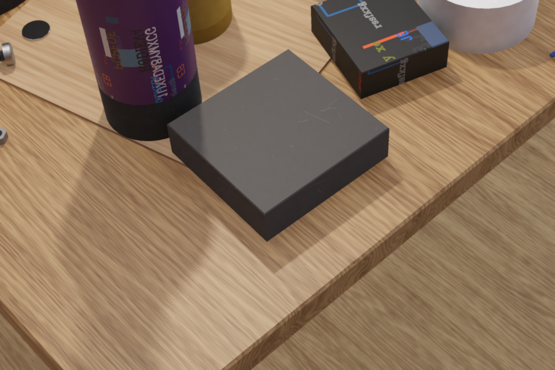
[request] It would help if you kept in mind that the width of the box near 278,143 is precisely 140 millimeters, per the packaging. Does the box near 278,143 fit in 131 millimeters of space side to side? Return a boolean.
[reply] false
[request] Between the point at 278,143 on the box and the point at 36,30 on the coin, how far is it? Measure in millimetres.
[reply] 303 millimeters
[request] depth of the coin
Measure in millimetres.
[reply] 1014 millimeters
